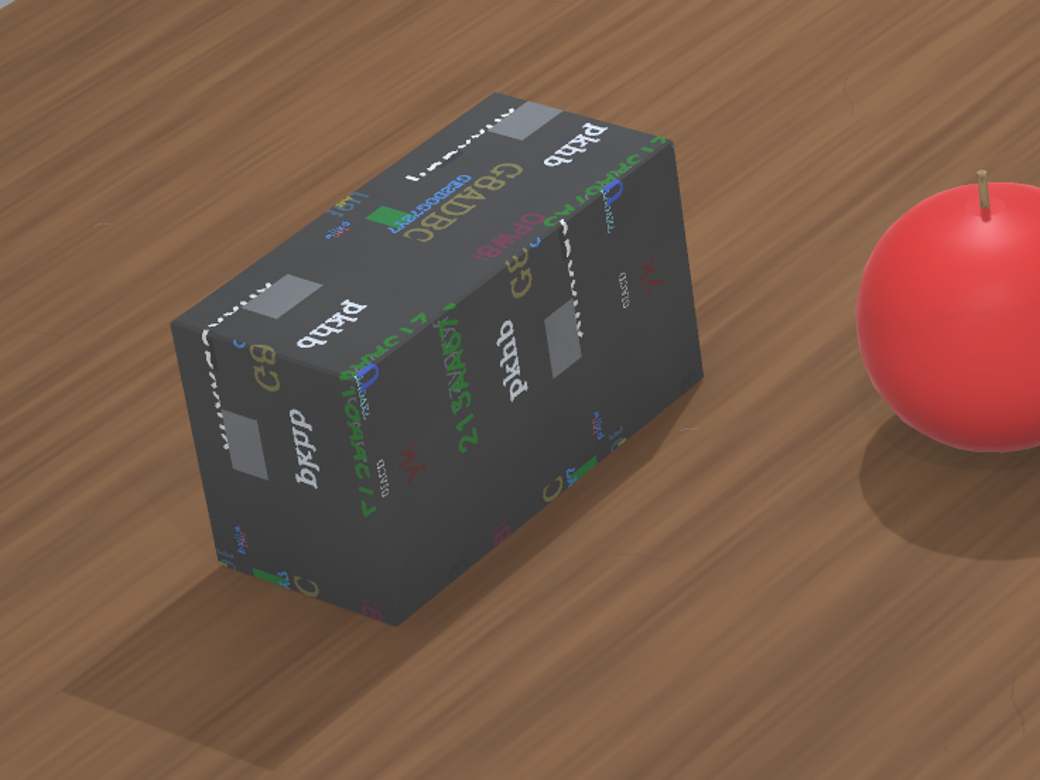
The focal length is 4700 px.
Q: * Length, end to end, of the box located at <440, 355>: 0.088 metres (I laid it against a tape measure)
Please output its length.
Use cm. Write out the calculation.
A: True size ≈ 8.8 cm, as given
There's nothing to calculate: the length is 8.8 cm.
